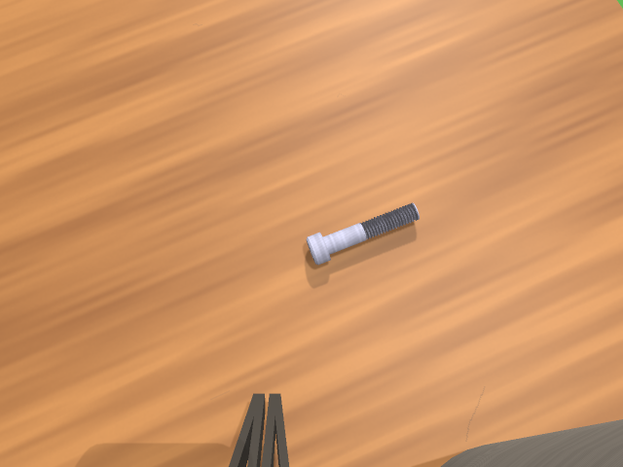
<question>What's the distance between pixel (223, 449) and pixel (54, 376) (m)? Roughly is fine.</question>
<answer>about 0.05 meters</answer>
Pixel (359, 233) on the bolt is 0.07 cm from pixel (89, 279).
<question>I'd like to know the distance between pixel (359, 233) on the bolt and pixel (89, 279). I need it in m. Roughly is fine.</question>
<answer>That 0.07 cm doesn't fit this picture. I'd estimate 0.07 meters.</answer>
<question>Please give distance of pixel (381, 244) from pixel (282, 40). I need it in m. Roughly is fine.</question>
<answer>about 0.07 meters</answer>
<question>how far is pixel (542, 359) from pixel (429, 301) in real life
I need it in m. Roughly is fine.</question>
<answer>about 0.03 meters</answer>
